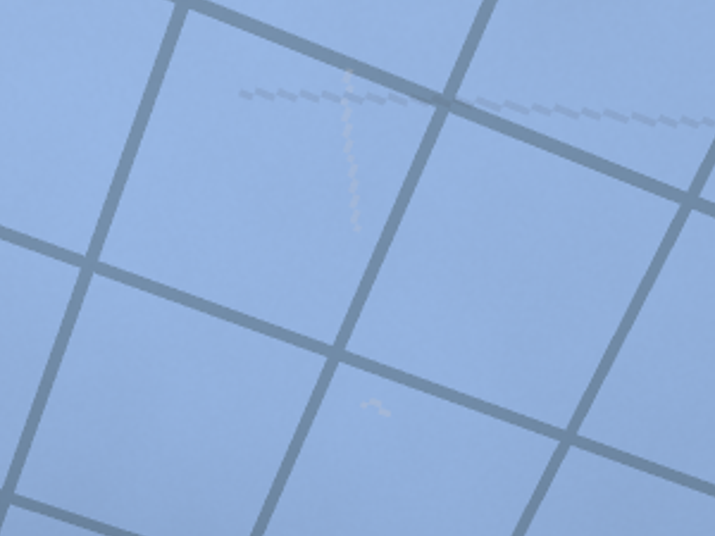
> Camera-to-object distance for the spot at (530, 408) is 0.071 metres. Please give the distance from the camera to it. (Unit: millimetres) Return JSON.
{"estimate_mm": 71}
